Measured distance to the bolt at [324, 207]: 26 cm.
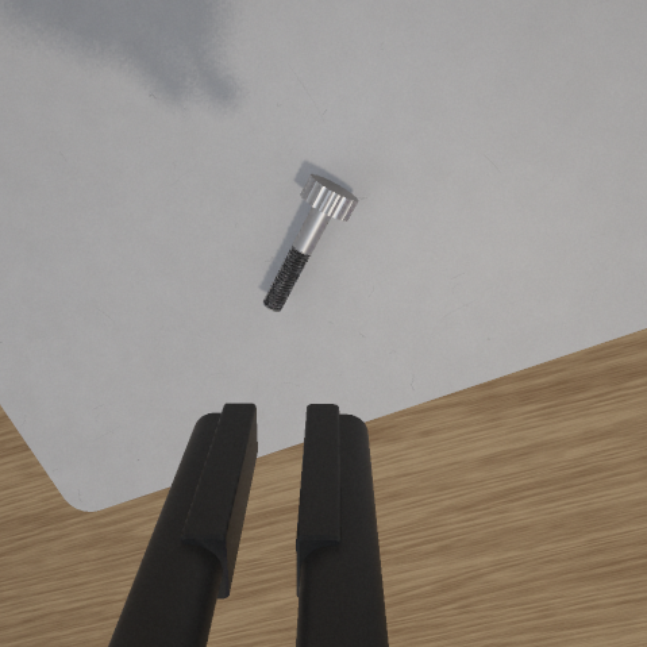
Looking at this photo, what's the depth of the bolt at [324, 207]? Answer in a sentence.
It's 26 cm away.
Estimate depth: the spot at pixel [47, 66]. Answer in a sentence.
The camera is 26.7 cm from the spot at pixel [47, 66].
